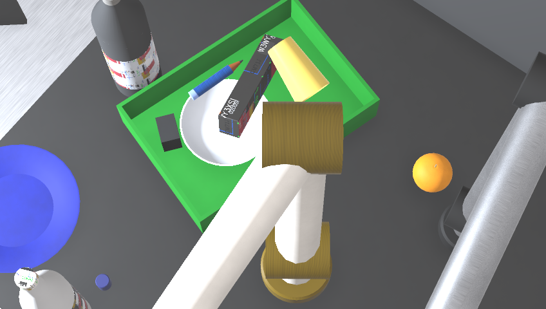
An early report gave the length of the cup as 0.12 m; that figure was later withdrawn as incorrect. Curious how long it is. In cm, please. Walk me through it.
Distance from the camera: about 163.9 cm
Edge pixels: (278, 43), (313, 94)
Span in the image = sqrt((313 - 278)^2 + (94 - 43)^2) = 62 px
Focal length: about 950 px
Physical span = distance from the camera * span in the image / focal length = 163.9 * 62 / 950 = 10.7 cm
